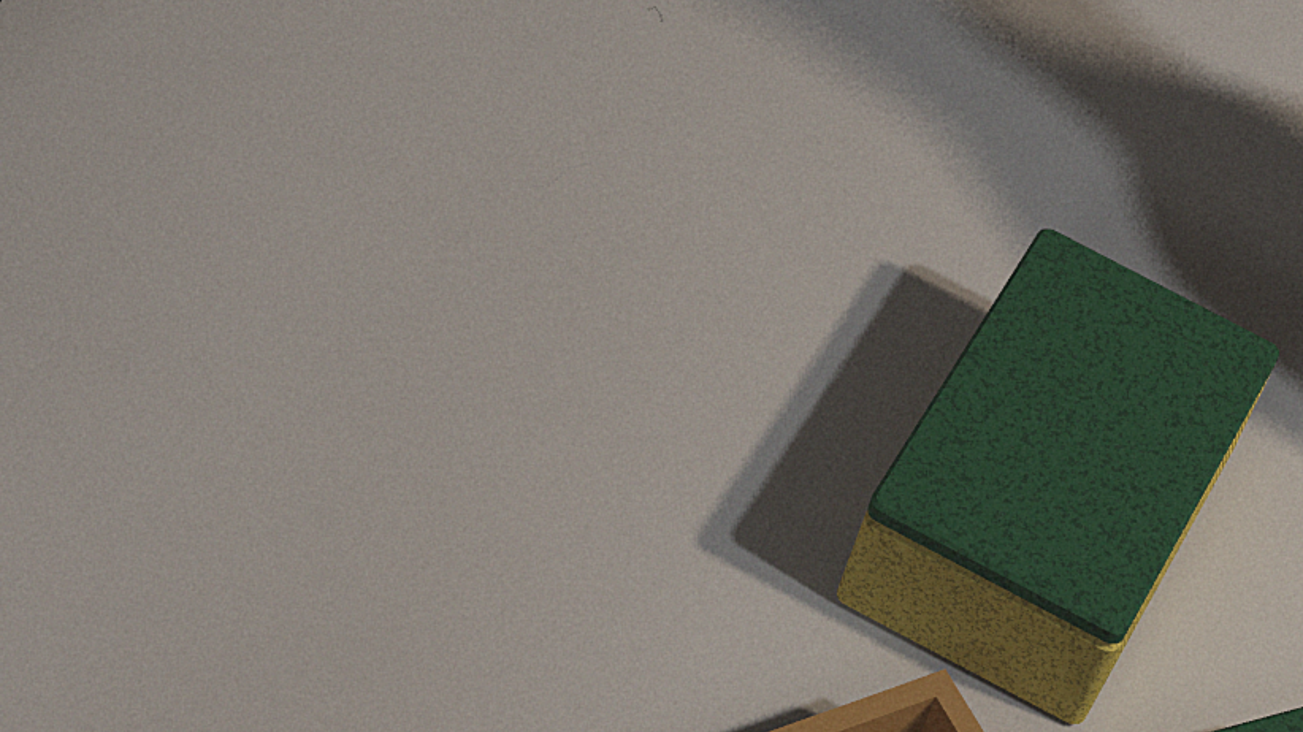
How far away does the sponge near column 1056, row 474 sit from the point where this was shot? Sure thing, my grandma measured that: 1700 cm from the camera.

Roughly 89.4 cm. The 1700 cm figure must have the wrong number or unit.

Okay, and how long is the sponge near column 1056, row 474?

10.6 cm

